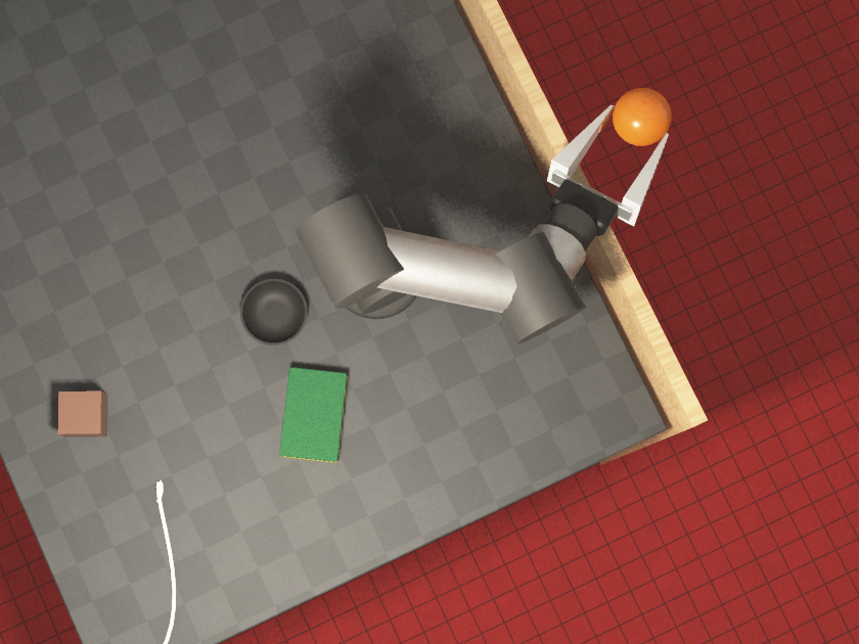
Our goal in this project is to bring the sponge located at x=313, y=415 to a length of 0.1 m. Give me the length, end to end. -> The longest visible dimension of the sponge located at x=313, y=415 is 0.11 m.
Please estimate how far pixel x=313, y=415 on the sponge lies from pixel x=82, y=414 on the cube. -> From pixel x=313, y=415 on the sponge to pixel x=82, y=414 on the cube it is 0.29 m.
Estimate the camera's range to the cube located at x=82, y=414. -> In camera coordinates, the cube located at x=82, y=414 has a depth of 2.11 m.
